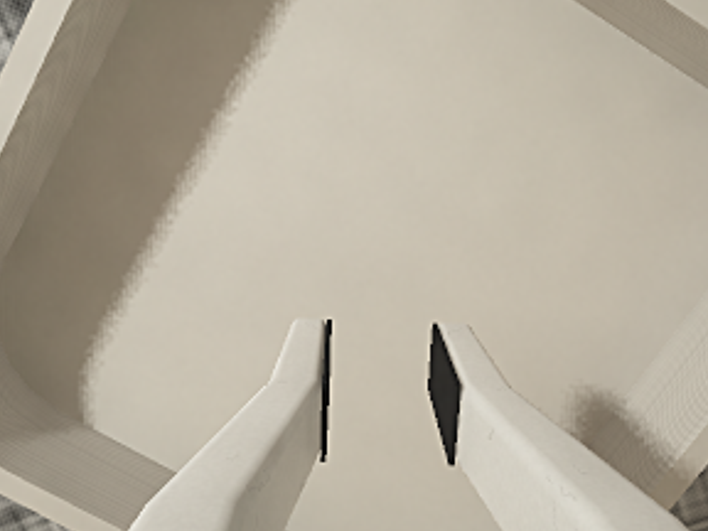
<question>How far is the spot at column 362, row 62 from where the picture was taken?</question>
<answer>About 16.9 cm.</answer>
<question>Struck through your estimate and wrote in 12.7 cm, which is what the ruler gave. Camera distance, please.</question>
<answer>12.7 cm.</answer>
